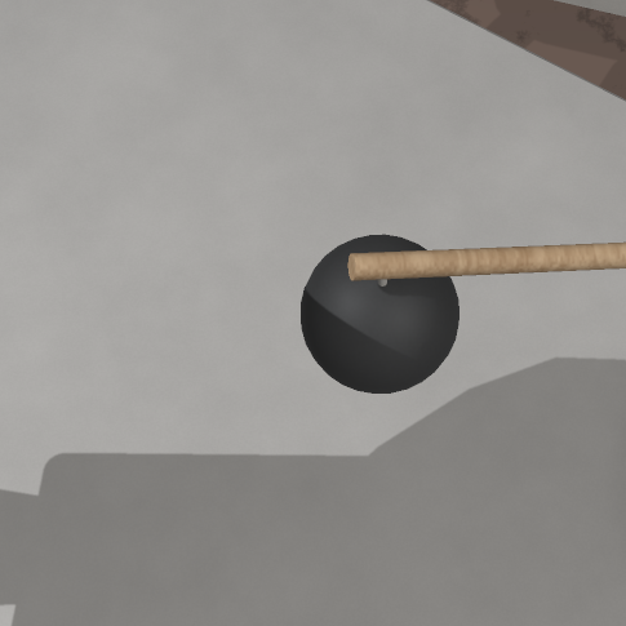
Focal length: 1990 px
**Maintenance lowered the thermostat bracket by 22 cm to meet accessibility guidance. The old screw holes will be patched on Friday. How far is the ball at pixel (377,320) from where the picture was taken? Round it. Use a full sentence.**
The distance from the camera to the ball at pixel (377,320) is 51 cm.

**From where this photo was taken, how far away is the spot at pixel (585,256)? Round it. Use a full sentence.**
The spot at pixel (585,256) sits 52 cm from the camera.

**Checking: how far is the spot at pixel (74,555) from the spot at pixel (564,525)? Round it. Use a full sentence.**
Between the spot at pixel (74,555) and the spot at pixel (564,525), the distance is 18 cm.

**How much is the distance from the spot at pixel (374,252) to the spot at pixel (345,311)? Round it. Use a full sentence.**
The vector from the spot at pixel (374,252) to the spot at pixel (345,311) has a length of 2 cm.

